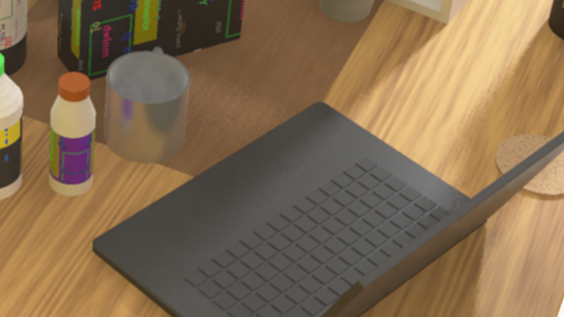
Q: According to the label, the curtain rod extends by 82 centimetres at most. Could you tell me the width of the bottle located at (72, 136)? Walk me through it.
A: Depth ≈ 150.8 cm
Endpoints: (51, 133), (94, 133)
Apparent size = 94 - 51 = 43 px
Focal length ≈ 1550 px
Real size = depth * apparent size / focal length = 150.8 * 43 / 1550 = 4.2 cm
